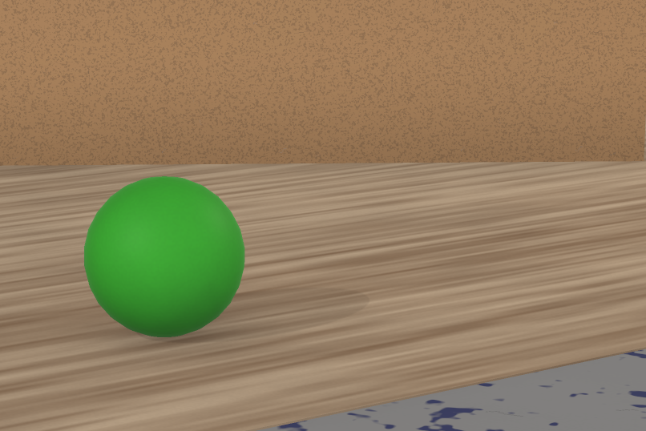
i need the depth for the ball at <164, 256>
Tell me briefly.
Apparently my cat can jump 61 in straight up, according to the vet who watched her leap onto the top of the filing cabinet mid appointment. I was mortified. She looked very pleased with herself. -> Somewhere near 19.5 in.
